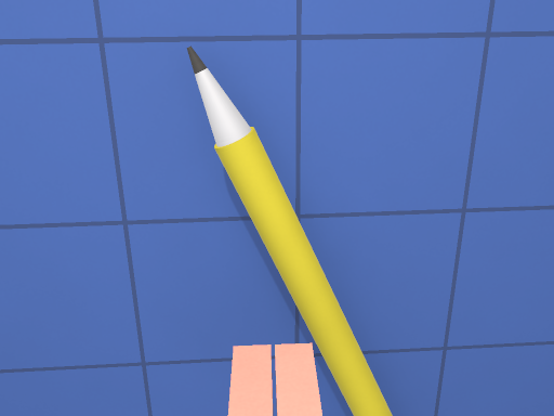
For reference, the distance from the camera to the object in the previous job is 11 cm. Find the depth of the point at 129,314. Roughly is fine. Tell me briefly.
The range from the camera to the point at 129,314 is 14 cm.

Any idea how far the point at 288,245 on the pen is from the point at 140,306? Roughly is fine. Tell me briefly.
From the point at 288,245 on the pen to the point at 140,306 it is 5 cm.

